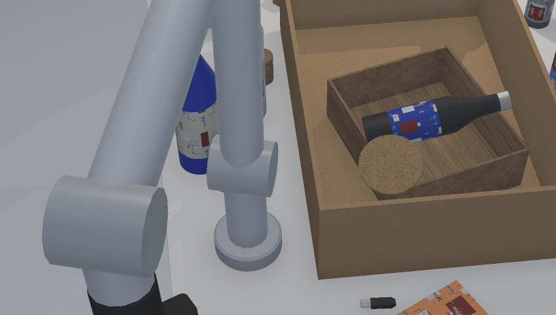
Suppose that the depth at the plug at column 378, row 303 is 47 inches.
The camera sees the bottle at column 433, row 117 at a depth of 49 inches.
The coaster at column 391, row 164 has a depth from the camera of 48 inches.
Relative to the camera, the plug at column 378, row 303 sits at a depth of 47 inches.
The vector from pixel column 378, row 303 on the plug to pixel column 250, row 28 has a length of 16 inches.
